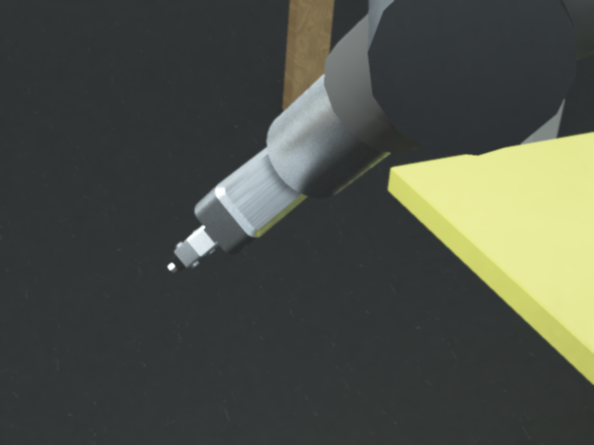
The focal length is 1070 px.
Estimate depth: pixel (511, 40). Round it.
around 45 cm
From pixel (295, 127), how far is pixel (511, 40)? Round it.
around 15 cm
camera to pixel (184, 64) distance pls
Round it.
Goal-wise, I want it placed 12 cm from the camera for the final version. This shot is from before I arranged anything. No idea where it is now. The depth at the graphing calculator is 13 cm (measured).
around 282 cm
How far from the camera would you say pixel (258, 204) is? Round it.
around 58 cm
